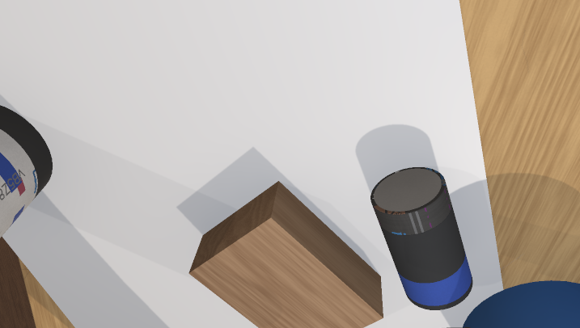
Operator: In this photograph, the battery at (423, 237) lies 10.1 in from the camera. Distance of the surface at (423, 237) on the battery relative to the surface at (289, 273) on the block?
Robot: Straight line: 3.1 in.
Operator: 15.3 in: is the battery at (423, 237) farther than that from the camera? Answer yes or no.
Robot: No
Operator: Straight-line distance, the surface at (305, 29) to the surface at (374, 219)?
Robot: It comes to 4.8 in.
